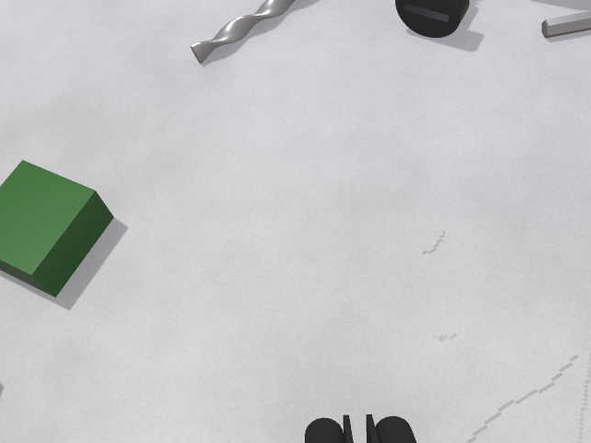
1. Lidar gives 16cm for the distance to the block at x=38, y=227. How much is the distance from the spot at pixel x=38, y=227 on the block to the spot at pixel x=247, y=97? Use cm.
Measured point to point, the spot at pixel x=38, y=227 on the block and the spot at pixel x=247, y=97 are 6.9cm apart.
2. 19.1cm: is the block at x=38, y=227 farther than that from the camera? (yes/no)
no
